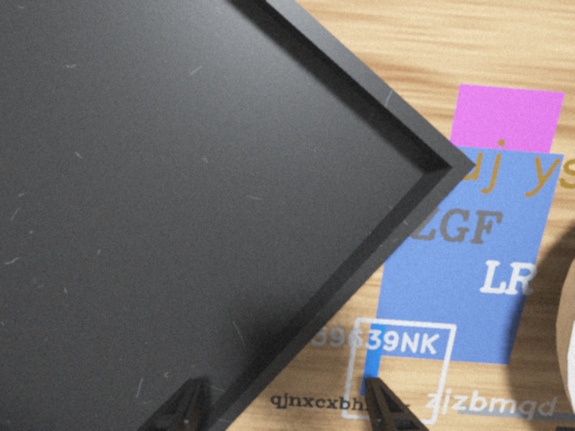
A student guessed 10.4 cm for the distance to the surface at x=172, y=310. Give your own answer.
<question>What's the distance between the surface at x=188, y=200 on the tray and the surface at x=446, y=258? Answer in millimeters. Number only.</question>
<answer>94</answer>
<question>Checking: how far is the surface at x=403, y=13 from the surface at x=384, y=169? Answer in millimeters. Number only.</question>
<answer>48</answer>
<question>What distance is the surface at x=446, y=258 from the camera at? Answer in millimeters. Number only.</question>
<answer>133</answer>
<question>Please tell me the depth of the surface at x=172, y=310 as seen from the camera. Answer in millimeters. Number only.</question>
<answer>135</answer>
